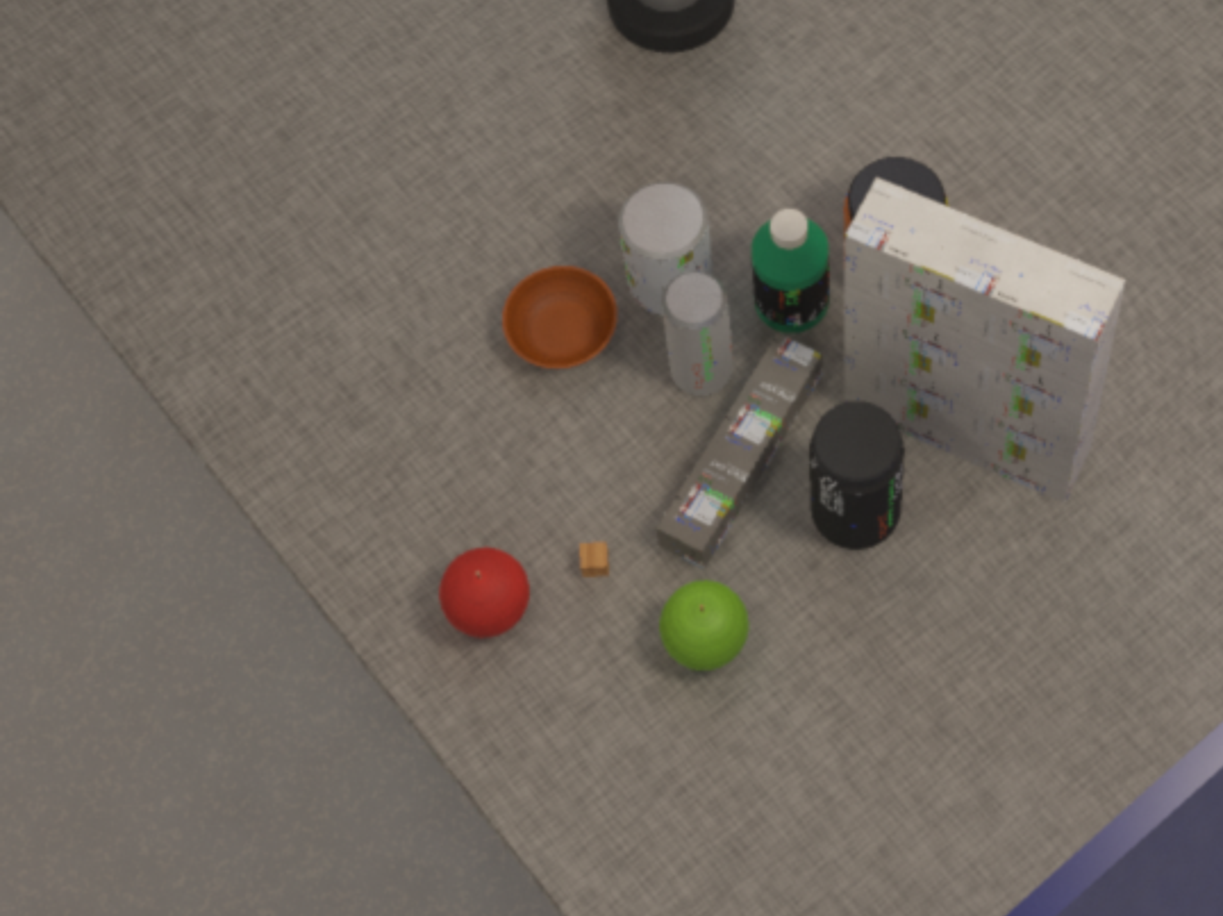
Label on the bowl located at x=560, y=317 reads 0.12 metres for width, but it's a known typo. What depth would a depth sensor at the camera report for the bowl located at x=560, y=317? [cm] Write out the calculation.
Actual size ≈ 9.6 cm
Edges: (503, 317), (617, 317)
Size in pixels = 617 − 503 = 114 px
Focal length ≈ 2530 px
Distance from the camera = focal length × actual size ÷ size in pixels = 2530 × 9.6 ÷ 114 = 213.1 cm
